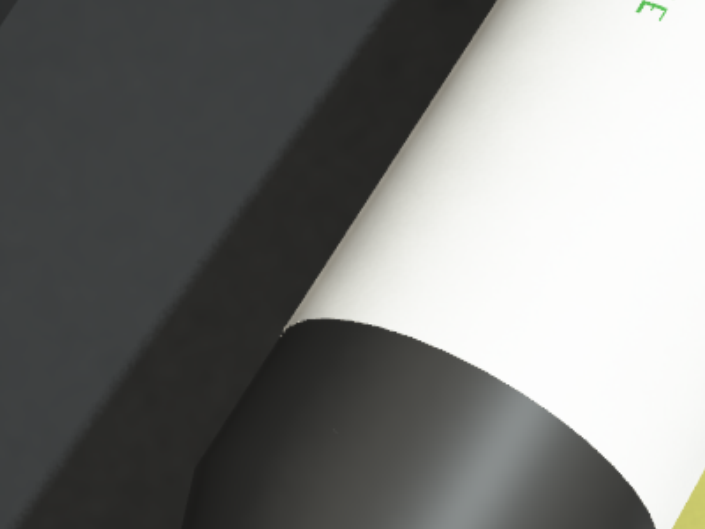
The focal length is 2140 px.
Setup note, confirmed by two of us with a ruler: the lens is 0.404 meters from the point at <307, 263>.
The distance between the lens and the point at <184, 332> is 0.4 meters.
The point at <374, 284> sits 0.284 meters from the camera.
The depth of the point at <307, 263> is 0.404 meters.
